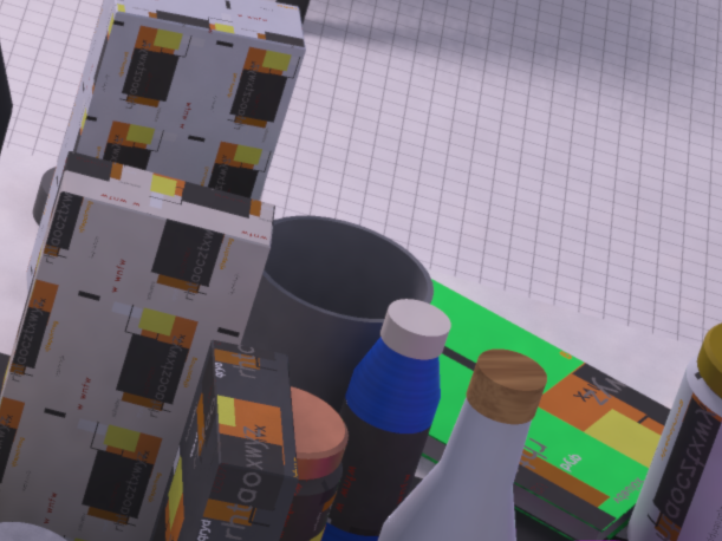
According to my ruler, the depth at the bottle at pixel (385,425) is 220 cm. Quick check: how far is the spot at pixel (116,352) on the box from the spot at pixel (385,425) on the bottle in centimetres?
14
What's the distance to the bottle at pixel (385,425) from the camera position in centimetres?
220
